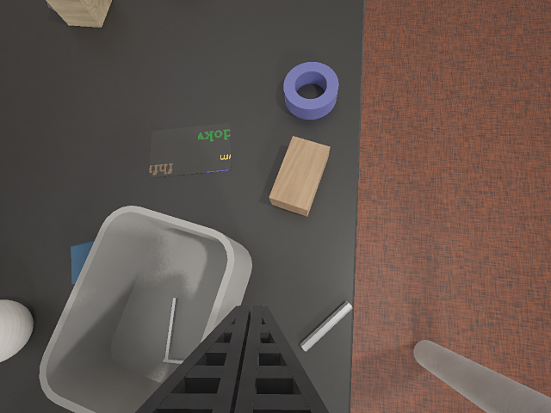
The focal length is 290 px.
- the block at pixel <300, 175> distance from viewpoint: 25.9 cm.
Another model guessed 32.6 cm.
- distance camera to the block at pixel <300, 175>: 25.9 cm.
